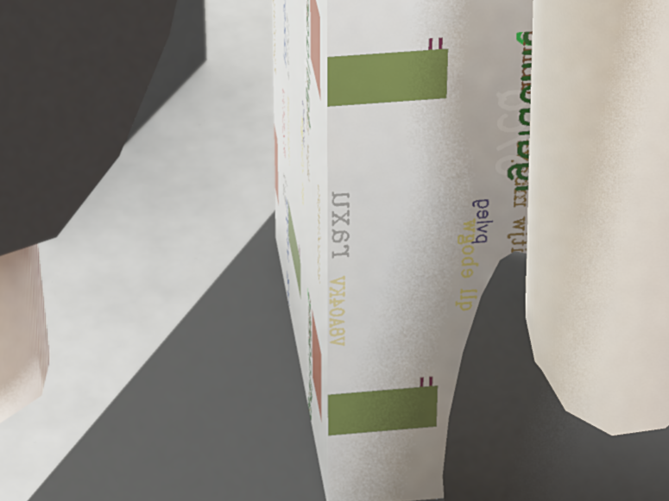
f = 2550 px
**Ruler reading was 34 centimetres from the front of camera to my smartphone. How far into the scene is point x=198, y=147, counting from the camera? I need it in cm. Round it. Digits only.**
270

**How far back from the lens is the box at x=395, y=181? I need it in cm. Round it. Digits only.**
80

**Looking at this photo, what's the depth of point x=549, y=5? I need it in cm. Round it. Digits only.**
63

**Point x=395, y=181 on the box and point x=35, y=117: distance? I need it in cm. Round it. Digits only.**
52

